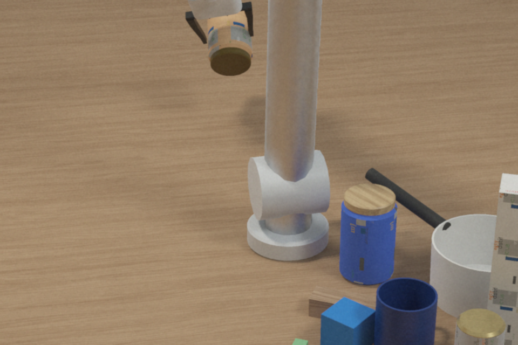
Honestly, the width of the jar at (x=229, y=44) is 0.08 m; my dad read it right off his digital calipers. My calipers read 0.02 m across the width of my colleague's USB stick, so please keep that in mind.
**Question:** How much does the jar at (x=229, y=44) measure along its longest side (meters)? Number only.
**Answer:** 0.11

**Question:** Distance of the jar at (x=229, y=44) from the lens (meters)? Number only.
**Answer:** 2.25

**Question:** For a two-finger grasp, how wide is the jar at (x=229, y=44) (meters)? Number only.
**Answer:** 0.08

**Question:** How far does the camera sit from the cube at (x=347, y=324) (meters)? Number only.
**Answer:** 1.7

